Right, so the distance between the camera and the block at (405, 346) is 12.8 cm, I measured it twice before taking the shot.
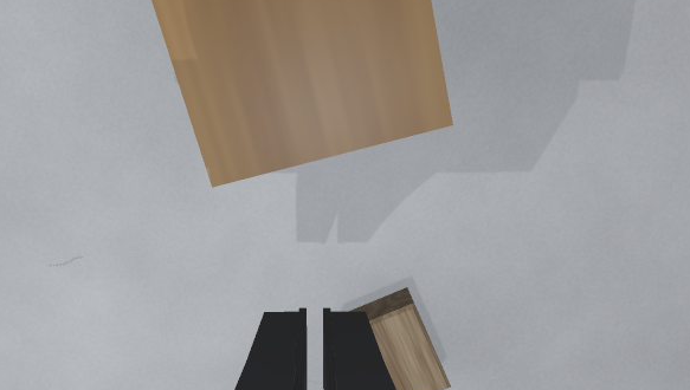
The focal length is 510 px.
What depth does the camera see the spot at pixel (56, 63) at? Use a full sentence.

The camera is separated from the spot at pixel (56, 63) by 11.8 cm.

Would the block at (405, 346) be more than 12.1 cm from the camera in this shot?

Yep

